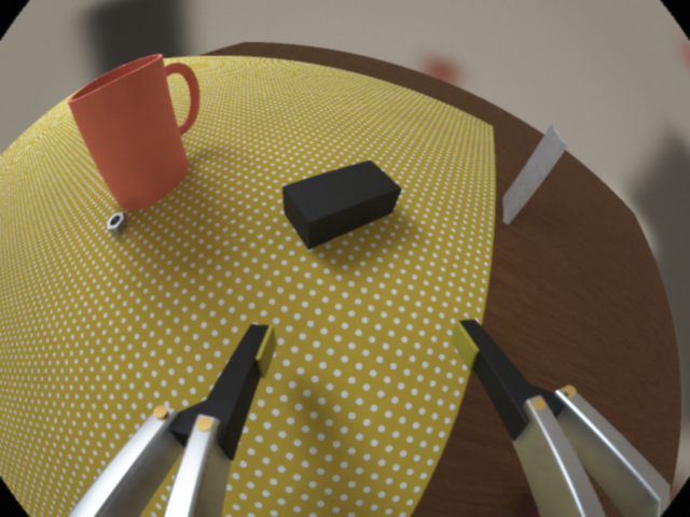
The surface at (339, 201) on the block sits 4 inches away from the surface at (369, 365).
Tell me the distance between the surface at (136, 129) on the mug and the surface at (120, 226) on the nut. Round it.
3 inches
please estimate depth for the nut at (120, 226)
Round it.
6 inches
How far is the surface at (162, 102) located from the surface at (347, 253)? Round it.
7 inches
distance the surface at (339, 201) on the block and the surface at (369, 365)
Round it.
4 inches
